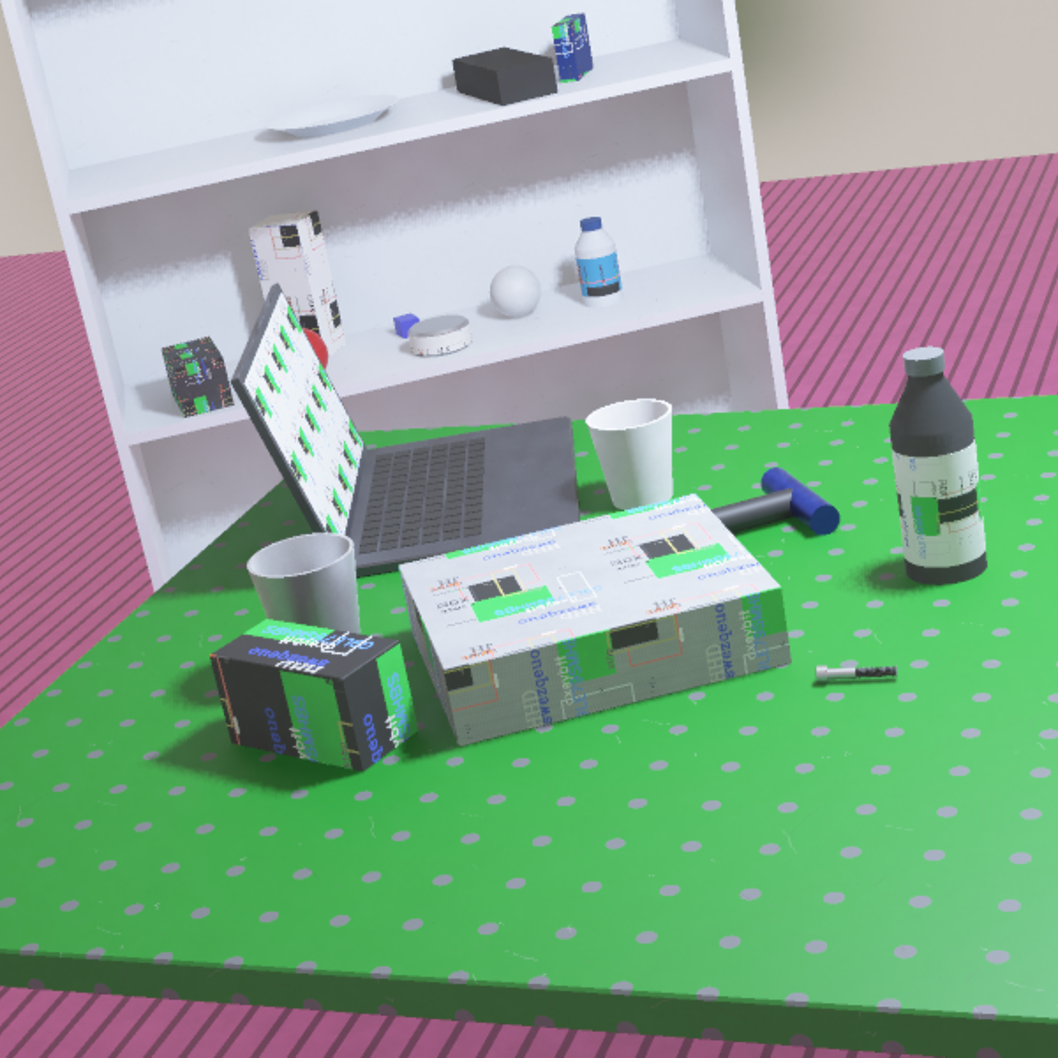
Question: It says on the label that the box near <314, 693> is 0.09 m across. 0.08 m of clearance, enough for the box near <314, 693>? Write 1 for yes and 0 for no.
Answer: 0

